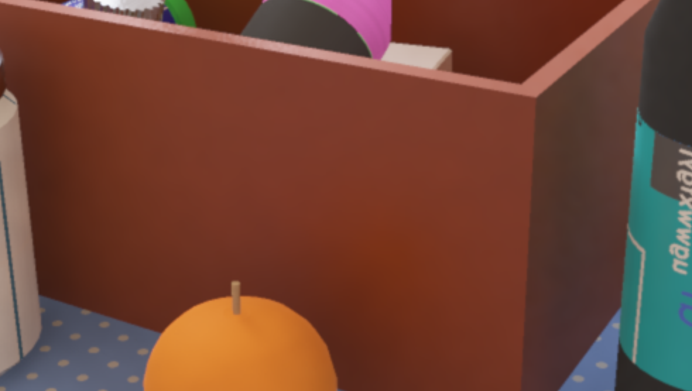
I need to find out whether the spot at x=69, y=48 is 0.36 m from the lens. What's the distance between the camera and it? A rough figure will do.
0.47 m

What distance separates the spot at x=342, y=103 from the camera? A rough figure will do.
0.42 m

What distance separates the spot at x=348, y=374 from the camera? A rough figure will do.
0.46 m

